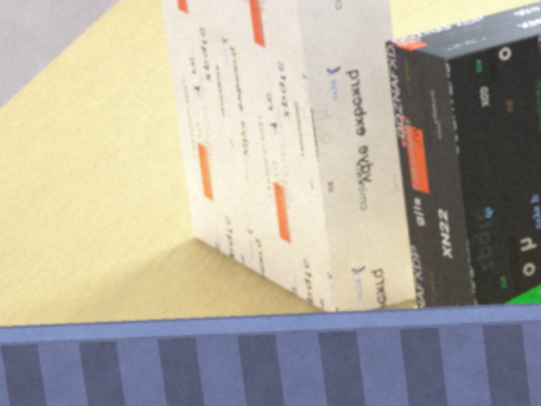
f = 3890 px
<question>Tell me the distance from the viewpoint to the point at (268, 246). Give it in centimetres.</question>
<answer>About 220 cm</answer>
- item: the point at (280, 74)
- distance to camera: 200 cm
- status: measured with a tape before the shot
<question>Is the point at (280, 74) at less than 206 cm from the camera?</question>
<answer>Yes</answer>
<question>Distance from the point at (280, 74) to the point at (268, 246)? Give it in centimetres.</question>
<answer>About 12 cm</answer>
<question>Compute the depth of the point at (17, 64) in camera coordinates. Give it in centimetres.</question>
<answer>About 484 cm</answer>
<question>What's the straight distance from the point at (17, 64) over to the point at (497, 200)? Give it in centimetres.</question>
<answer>About 308 cm</answer>
